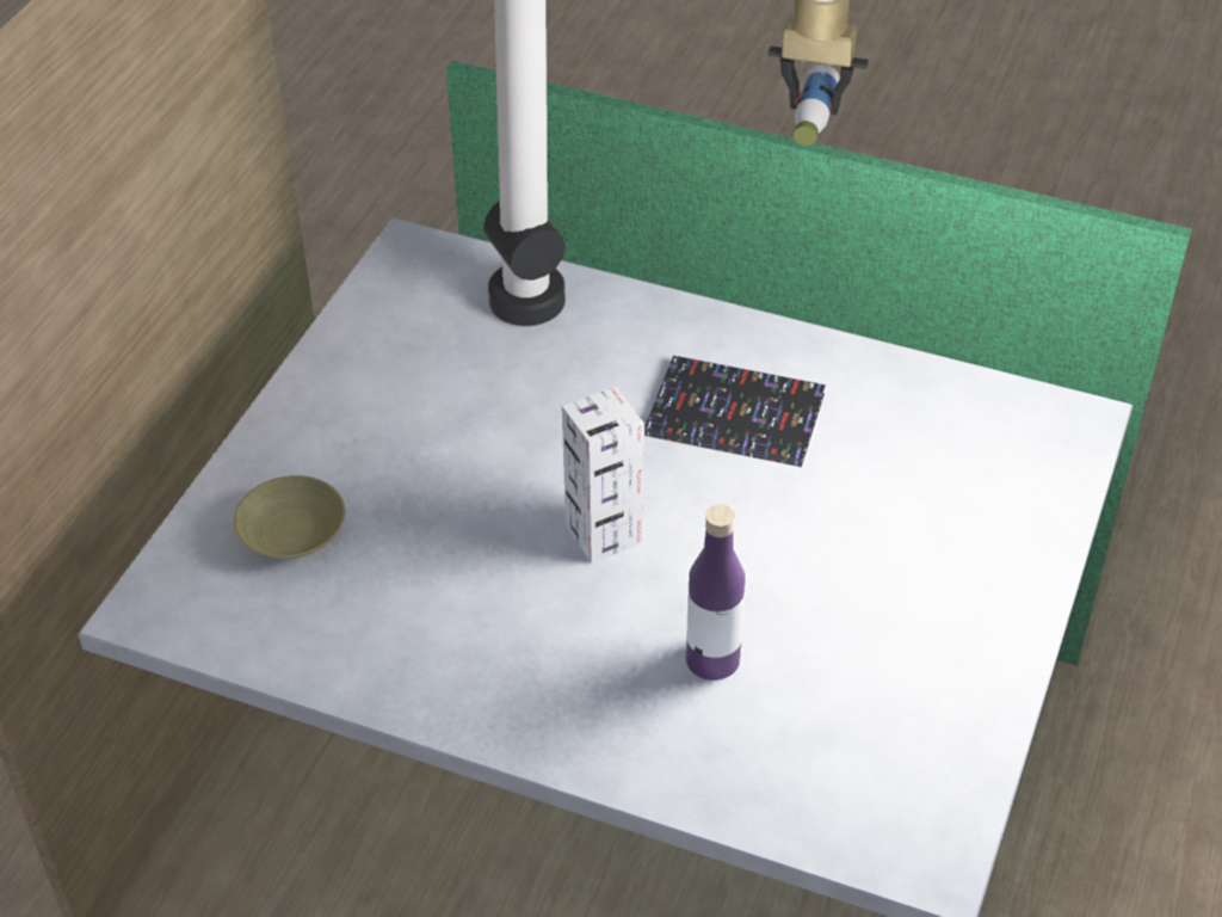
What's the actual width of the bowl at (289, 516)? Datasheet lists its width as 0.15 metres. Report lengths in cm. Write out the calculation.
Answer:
Actual span = 15.0 cm (as stated)
So the width is 15.0 cm.
